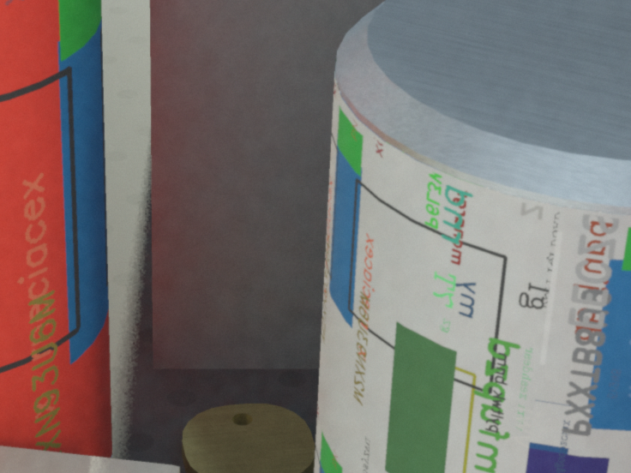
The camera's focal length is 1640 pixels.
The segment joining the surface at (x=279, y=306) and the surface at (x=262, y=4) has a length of 6.6 centimetres.
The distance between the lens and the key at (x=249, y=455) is 31.2 centimetres.
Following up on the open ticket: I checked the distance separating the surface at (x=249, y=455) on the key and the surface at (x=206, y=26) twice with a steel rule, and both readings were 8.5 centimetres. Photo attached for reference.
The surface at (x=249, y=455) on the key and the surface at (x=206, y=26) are 8.5 centimetres apart.
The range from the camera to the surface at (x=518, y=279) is 20.7 centimetres.
